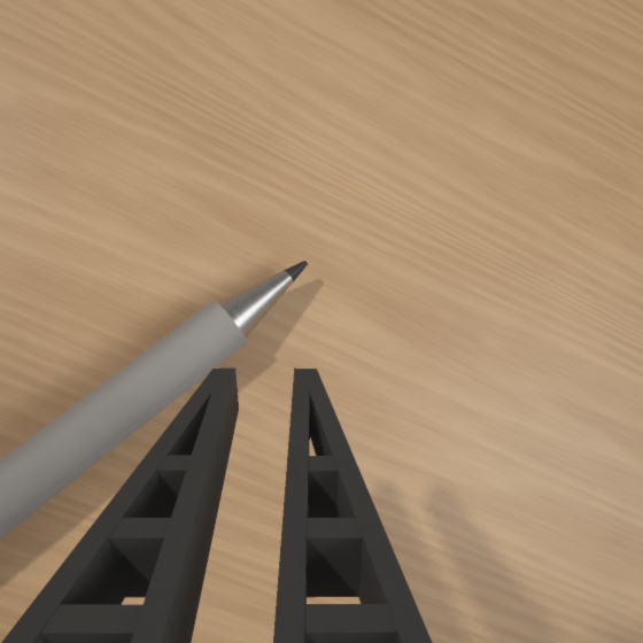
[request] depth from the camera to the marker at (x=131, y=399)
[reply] about 14.1 centimeters
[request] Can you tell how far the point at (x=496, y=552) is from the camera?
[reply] about 17.8 centimeters
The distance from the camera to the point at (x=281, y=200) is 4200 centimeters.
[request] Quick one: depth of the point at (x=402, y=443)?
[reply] about 17.5 centimeters
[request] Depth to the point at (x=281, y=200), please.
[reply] Roughly 17.4 centimeters. The 4200 centimeters figure must have the wrong number or unit.
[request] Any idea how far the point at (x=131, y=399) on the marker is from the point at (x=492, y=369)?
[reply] about 12.2 centimeters
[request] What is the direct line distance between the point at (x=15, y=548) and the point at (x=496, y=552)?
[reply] about 15.1 centimeters
